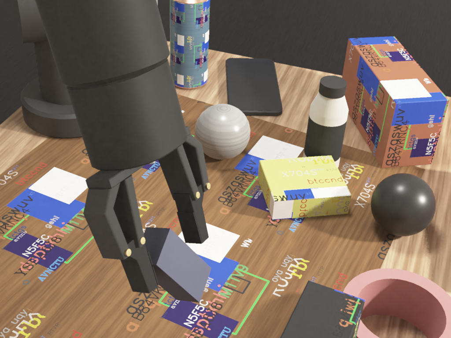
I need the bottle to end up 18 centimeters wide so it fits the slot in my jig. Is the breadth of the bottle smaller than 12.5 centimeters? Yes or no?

yes

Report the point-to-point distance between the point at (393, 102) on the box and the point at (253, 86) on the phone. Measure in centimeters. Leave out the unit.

23.6

